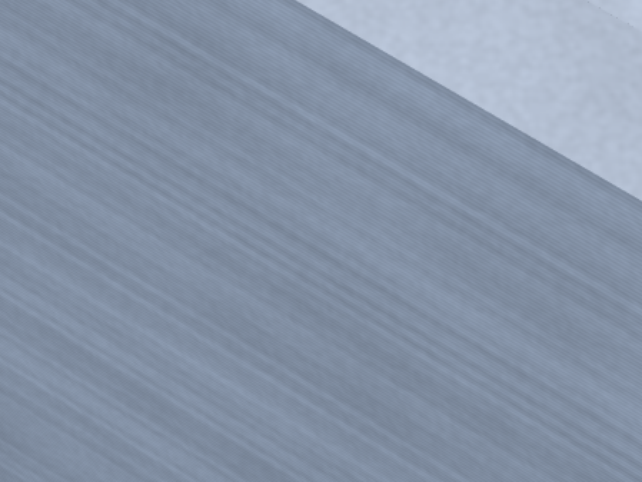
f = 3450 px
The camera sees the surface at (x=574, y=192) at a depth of 8.9 inches.
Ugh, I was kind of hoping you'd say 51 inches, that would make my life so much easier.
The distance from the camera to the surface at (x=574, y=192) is 8.9 inches.
